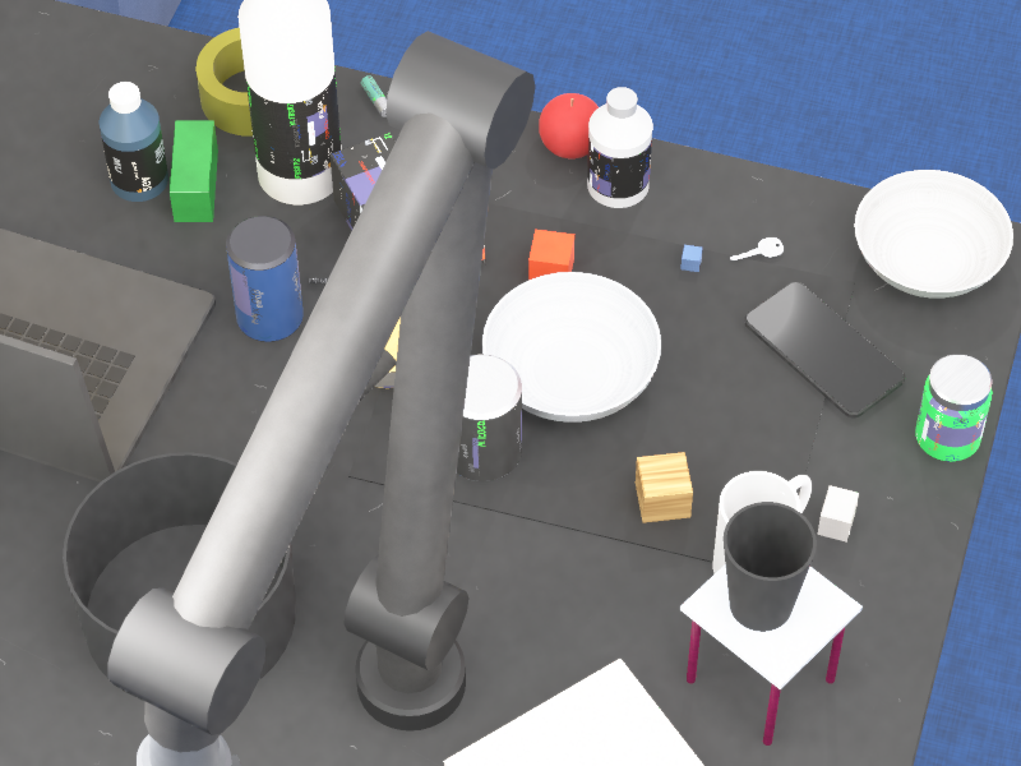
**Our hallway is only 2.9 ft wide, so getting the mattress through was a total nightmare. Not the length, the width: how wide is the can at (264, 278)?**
0.2 ft

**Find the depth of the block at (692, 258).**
8.7 ft

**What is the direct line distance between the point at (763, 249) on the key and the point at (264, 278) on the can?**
1.7 ft

